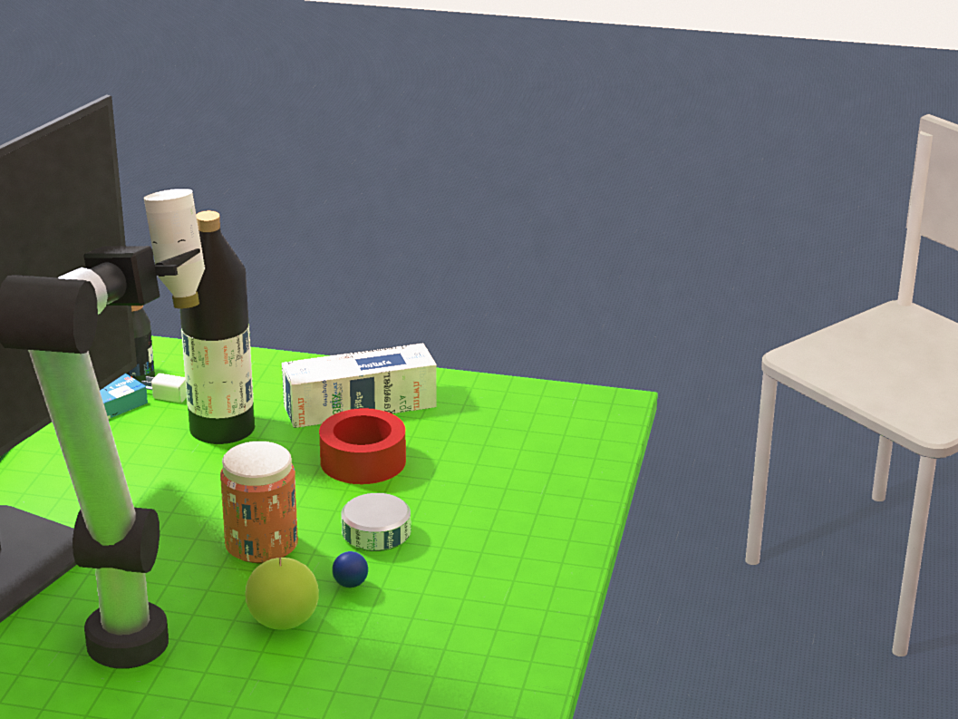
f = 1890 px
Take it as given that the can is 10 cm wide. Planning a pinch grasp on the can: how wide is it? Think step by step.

True size ≈ 10.0 cm (as stated)
There's nothing to calculate: the width is 10.0 cm.
